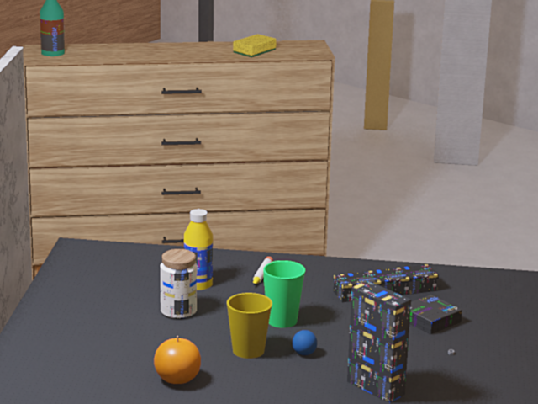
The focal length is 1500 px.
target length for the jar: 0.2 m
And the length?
I make the jar about 0.12 m.

